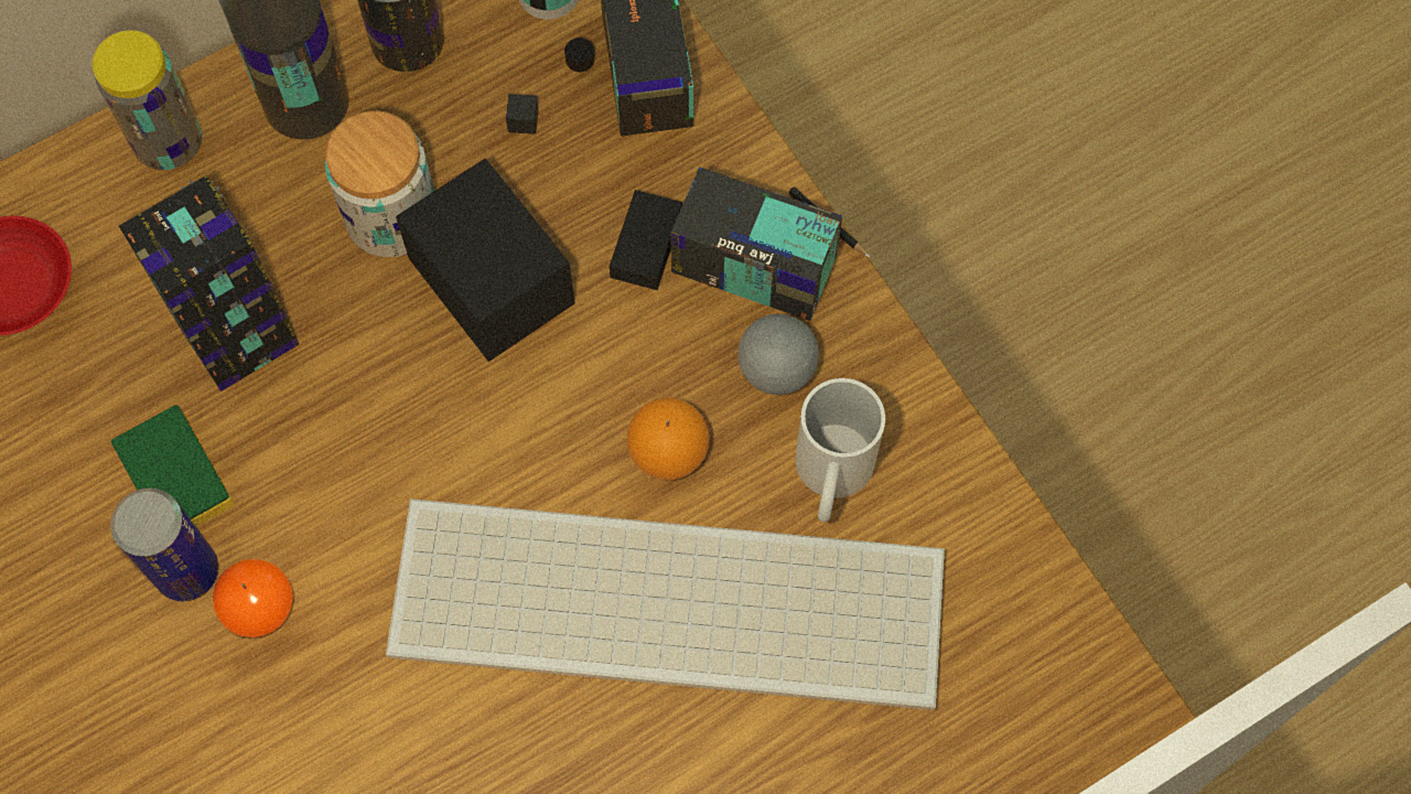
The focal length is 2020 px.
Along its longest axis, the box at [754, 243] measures 0.13 m.
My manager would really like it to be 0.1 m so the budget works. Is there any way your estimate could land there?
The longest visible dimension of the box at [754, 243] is 0.13 m.
